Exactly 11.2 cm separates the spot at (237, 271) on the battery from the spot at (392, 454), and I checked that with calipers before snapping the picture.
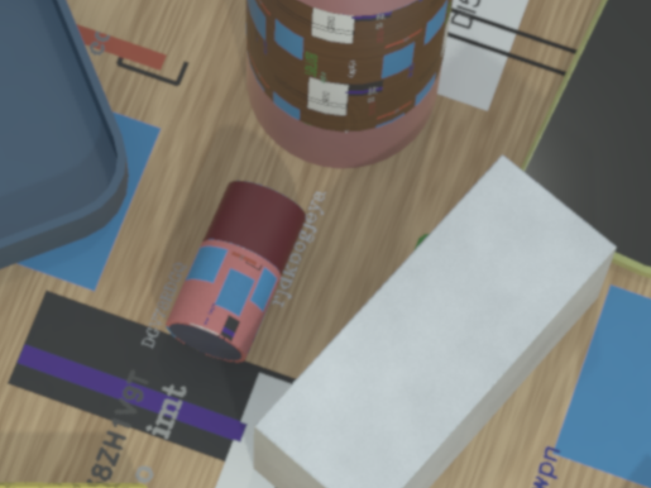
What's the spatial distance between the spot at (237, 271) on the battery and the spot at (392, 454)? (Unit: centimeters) 11.2
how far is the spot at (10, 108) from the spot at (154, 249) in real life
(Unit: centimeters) 9.1
